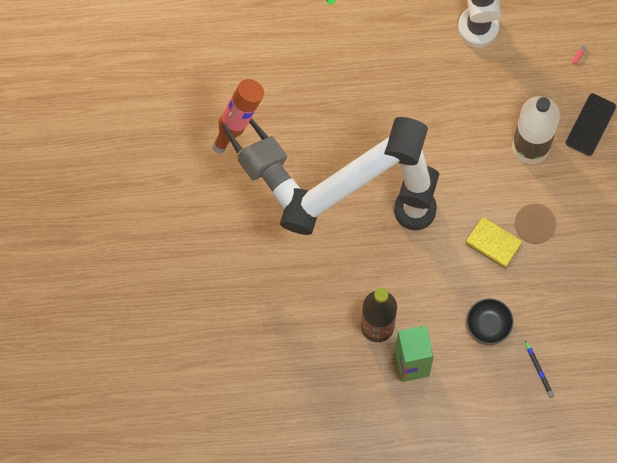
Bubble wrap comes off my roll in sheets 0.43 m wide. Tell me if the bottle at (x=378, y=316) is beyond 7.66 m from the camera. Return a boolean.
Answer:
False
